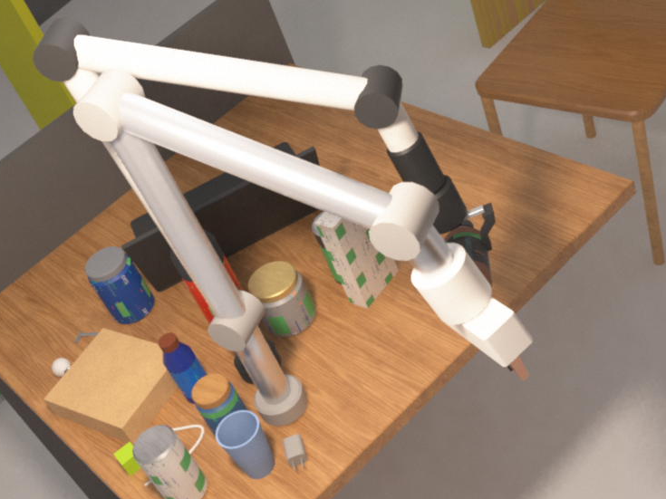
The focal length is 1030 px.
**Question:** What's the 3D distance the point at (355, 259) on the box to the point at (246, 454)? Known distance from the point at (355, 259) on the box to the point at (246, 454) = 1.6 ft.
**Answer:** 1.6 ft

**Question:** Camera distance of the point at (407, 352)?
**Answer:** 7 ft

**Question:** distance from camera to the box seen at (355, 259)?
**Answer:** 7.2 ft

